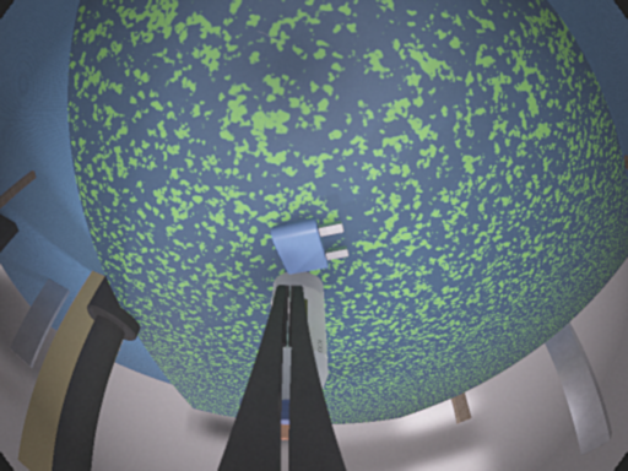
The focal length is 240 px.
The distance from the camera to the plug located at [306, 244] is 14.9 centimetres.
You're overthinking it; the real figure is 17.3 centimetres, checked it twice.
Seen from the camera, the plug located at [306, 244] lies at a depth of 17.3 centimetres.
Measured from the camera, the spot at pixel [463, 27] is 8.5 centimetres away.
